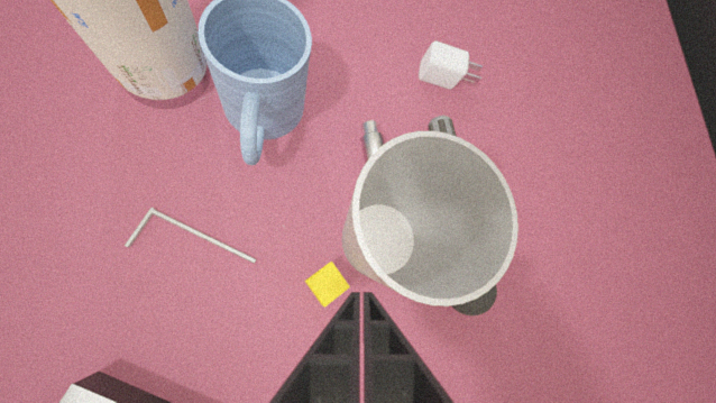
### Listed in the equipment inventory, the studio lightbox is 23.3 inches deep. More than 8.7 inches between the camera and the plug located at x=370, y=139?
yes

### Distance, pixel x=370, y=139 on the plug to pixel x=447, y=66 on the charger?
roughly 3.9 inches

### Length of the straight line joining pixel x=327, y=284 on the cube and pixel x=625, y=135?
roughly 14.3 inches

